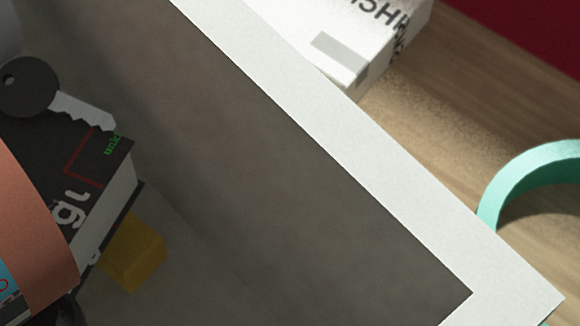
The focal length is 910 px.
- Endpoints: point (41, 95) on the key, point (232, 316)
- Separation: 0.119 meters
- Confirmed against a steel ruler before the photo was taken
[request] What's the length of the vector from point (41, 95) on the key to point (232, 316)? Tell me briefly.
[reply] Between point (41, 95) on the key and point (232, 316), the distance is 0.119 meters.
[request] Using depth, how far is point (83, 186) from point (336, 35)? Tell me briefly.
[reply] Measured point to point, point (83, 186) and point (336, 35) are 0.148 meters apart.
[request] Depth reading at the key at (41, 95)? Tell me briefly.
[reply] The camera is separated from the key at (41, 95) by 0.296 meters.
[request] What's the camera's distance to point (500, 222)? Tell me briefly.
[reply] Point (500, 222) is at a depth of 0.381 meters.
